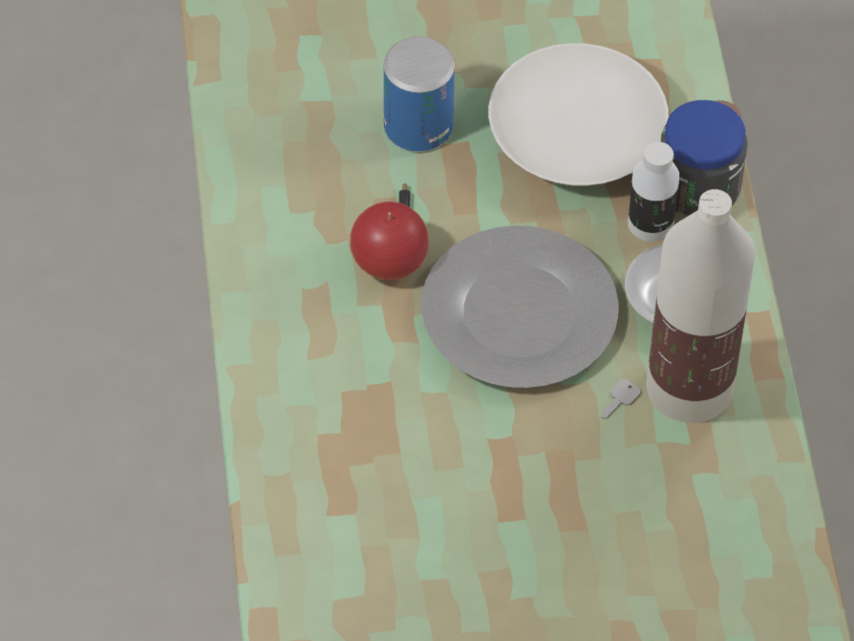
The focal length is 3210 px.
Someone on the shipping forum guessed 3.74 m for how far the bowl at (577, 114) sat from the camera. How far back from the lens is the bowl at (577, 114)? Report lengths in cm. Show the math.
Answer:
Actual size ≈ 18.9 cm
Edges: (489, 114), (668, 114)
Size in the image = 668 − 489 = 179 px
Distance = focal length × actual size / size in the image = 3210 × 18.9 / 179 = 338.9 cm
